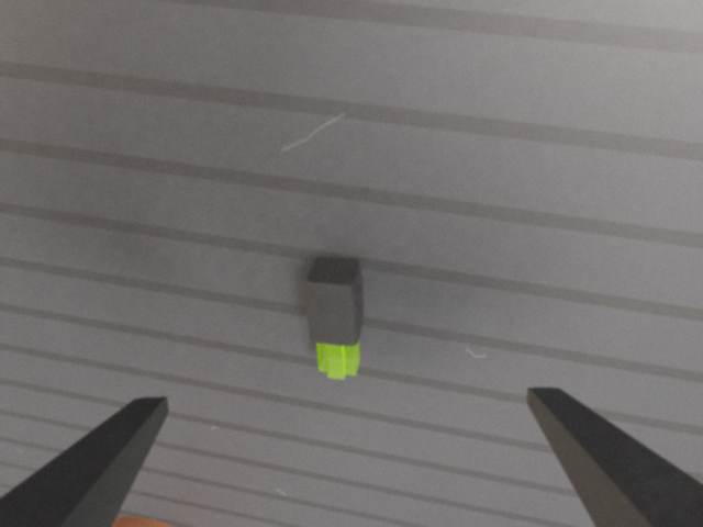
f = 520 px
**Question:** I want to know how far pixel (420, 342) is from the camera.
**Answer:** about 16.1 cm

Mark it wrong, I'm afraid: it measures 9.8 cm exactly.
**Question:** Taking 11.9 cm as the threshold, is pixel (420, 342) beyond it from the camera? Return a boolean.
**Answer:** false

